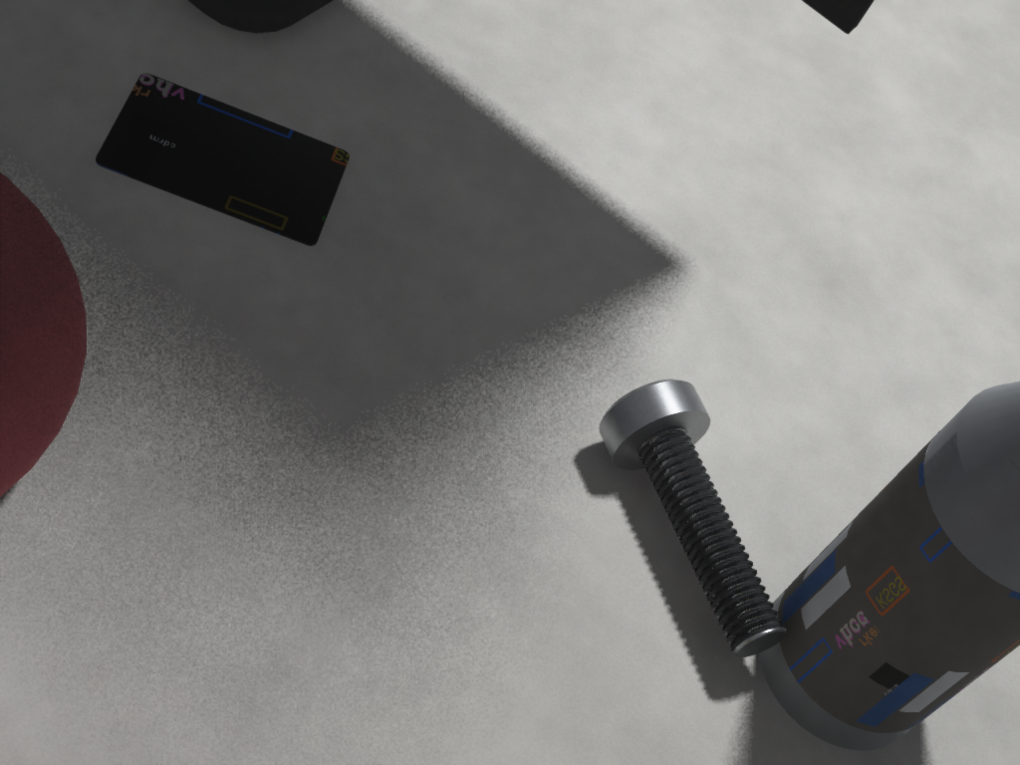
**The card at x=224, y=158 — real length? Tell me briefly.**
About 8.6cm.

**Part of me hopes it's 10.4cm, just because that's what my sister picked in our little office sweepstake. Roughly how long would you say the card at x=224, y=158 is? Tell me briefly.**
Around 8.6cm, longest side.

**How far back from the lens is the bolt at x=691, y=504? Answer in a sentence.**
That's 54.1cm.

